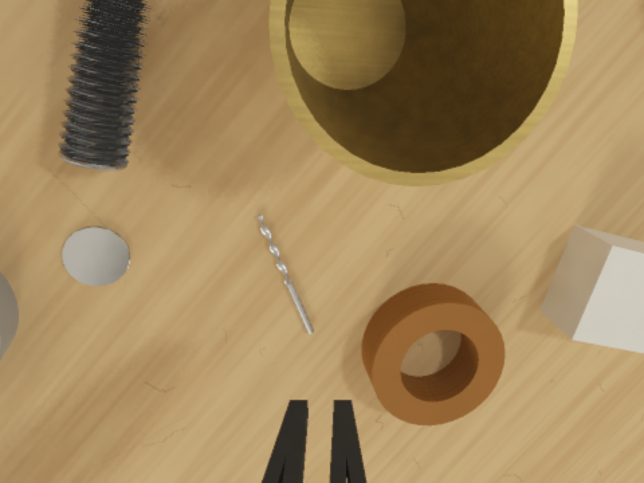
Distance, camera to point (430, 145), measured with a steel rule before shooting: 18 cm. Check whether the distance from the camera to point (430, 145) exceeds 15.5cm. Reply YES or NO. YES
